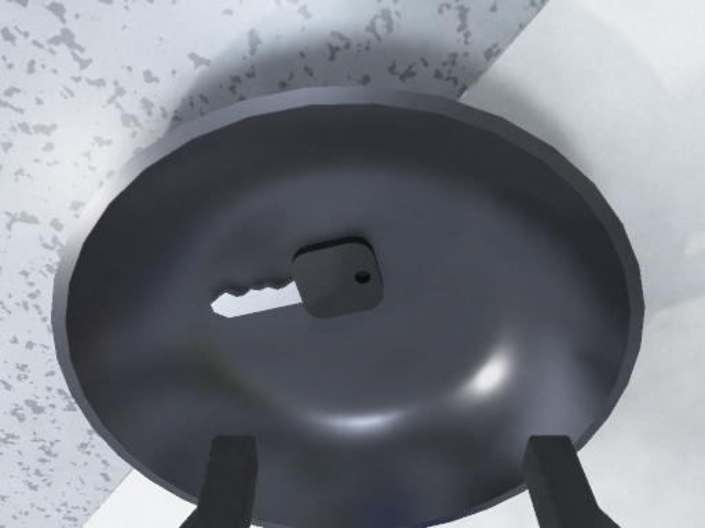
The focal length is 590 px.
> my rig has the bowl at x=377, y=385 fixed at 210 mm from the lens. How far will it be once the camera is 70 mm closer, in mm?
140 mm
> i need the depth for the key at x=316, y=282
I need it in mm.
179 mm
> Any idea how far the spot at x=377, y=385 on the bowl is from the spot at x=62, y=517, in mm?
165 mm
